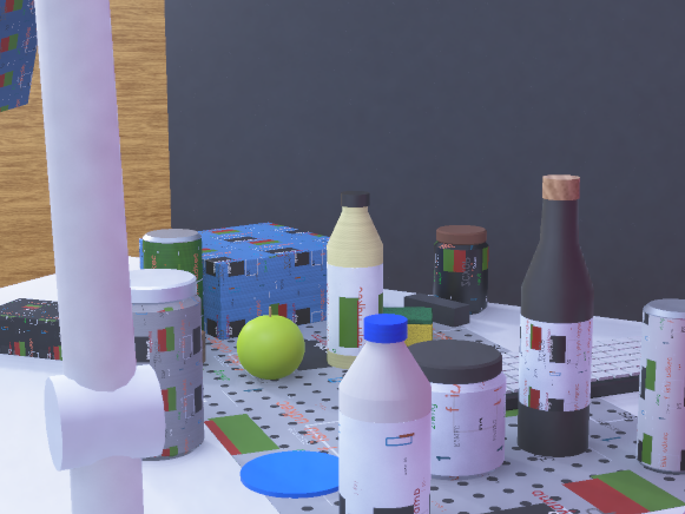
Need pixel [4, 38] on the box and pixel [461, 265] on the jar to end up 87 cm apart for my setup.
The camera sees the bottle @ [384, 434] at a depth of 80 cm.
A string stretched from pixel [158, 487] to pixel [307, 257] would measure 52 cm.
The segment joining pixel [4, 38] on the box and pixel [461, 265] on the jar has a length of 63 cm.
